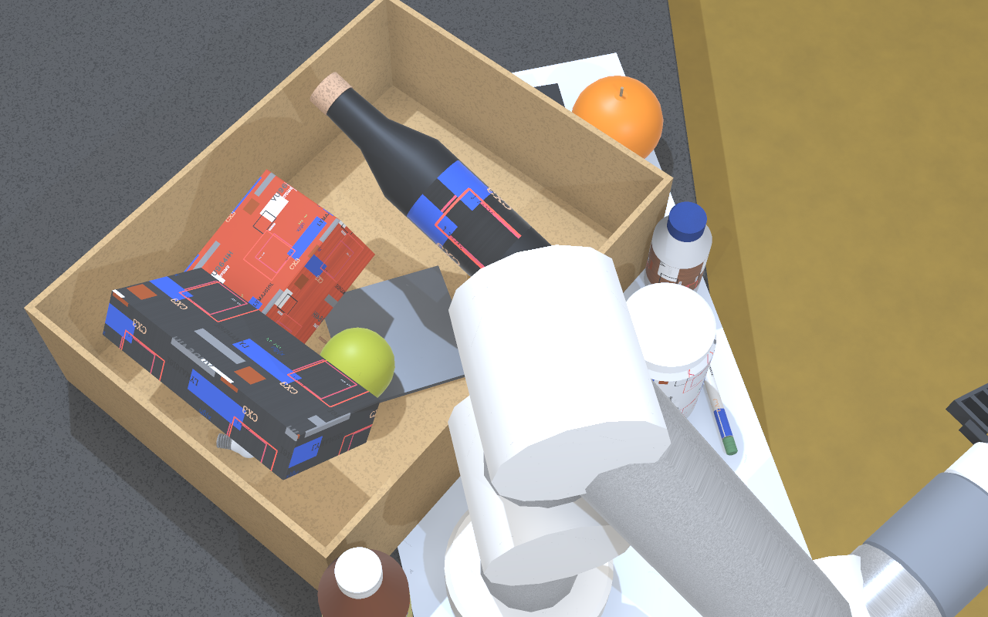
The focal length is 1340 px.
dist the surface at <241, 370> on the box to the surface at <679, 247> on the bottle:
36.7 cm
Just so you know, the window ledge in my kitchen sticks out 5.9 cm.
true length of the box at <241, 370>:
19.8 cm
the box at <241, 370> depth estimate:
90.5 cm
